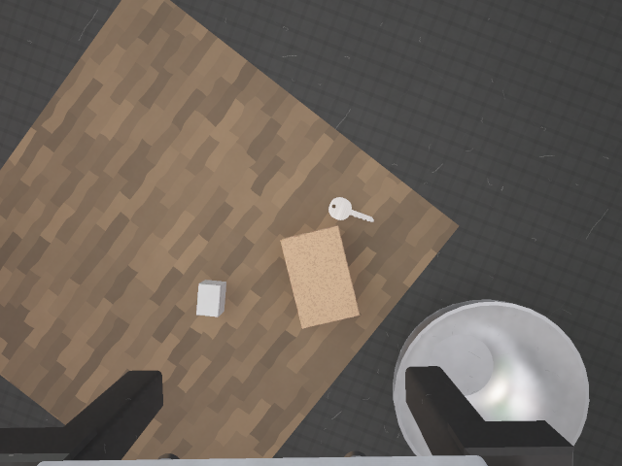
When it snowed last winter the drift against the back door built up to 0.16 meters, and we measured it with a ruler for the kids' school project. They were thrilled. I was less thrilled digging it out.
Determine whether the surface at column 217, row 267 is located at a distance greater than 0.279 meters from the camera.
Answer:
Yes
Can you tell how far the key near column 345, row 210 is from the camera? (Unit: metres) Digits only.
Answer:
0.348
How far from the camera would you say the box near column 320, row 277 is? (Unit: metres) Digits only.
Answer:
0.329
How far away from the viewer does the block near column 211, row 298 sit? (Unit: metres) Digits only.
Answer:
0.337
